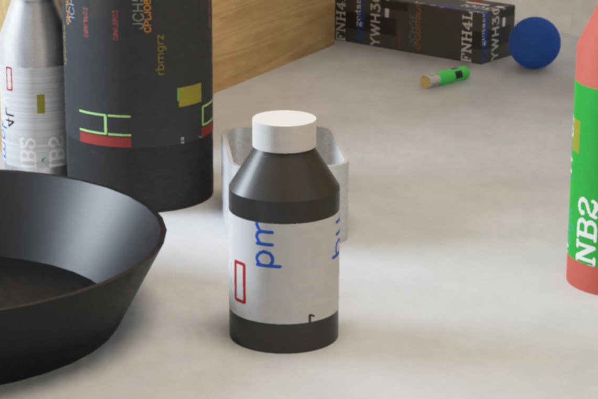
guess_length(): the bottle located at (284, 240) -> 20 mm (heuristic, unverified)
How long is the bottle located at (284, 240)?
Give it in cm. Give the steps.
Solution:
Depth ≈ 92.7 cm
Edges: (284, 110), (284, 353)
Size in pixels = 353 - 110 = 243 px
Focal length ≈ 1960 px
Real size = depth * size in pixels / focal length = 92.7 * 243 / 1960 = 11.5 cm
